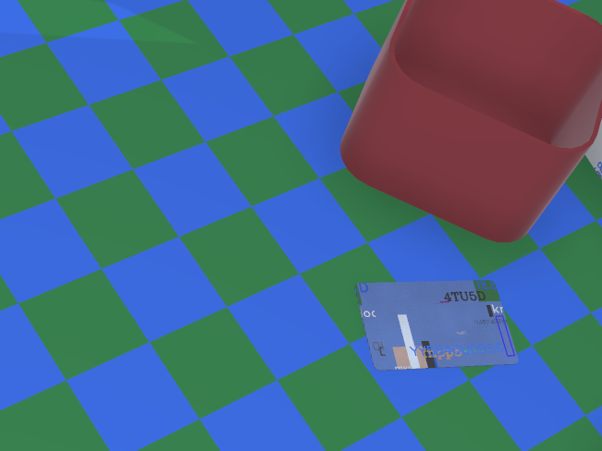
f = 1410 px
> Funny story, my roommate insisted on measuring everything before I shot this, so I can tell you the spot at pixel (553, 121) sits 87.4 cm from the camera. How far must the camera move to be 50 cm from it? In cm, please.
37.4 cm
